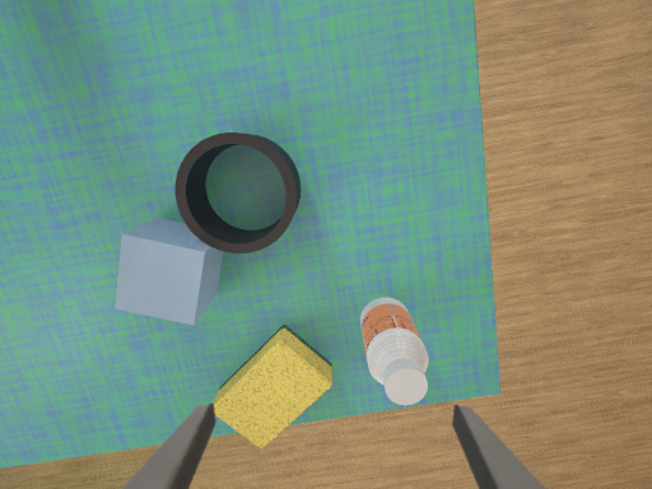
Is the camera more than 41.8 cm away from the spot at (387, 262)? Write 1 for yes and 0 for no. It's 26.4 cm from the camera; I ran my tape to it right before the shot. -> 0
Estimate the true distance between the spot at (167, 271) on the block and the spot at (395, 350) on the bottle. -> 13.9 cm
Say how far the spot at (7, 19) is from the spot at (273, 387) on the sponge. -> 28.6 cm
